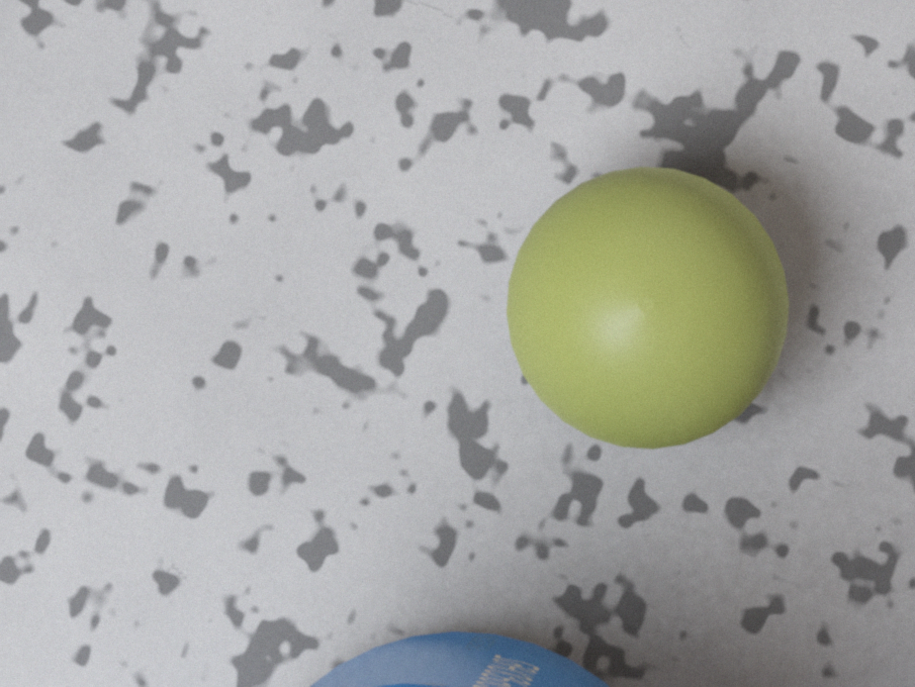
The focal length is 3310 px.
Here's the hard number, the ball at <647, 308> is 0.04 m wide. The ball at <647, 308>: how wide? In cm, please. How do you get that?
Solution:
Physical size ≈ 4.0 cm (your figure)
No estimate is needed, so the answer is 4.0 cm.
